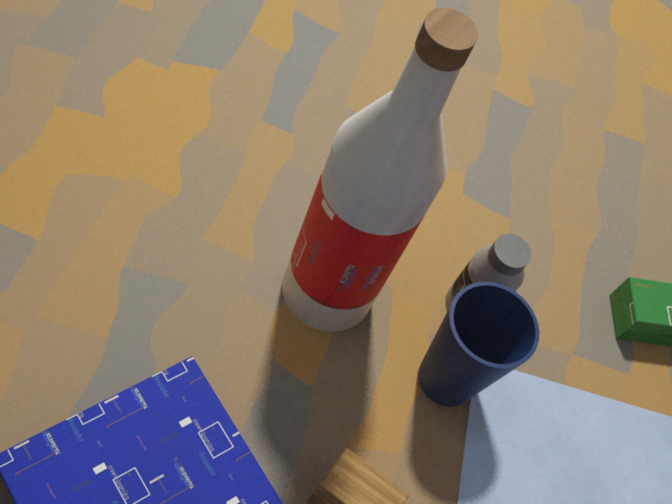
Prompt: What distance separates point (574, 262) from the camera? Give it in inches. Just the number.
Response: 31

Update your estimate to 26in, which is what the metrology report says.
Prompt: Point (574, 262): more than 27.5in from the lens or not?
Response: nope

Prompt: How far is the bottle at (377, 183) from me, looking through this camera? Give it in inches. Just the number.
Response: 17.6

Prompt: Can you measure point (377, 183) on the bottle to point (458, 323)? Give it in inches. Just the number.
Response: 5.8

